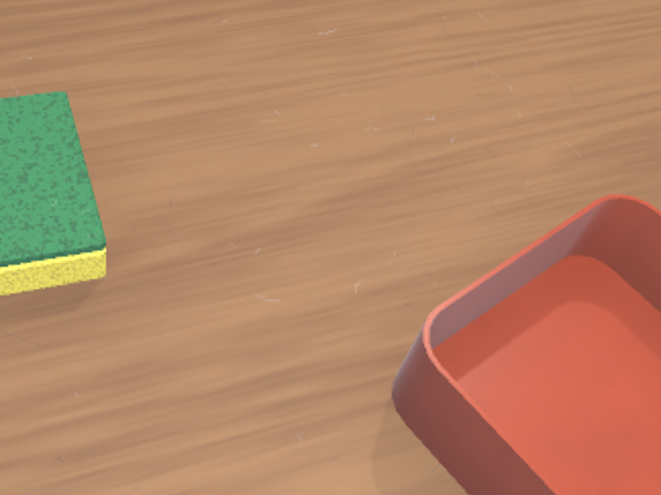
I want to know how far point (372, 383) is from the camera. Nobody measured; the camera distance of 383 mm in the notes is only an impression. About 376 mm.
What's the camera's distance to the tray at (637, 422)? About 387 mm.
